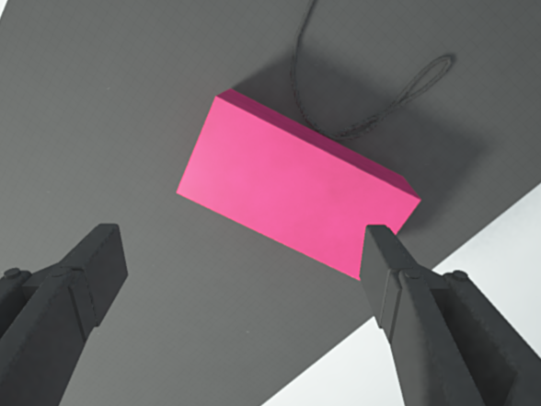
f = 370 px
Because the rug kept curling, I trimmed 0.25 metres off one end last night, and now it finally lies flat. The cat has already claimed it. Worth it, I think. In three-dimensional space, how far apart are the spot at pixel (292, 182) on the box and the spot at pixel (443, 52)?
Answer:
0.193 metres
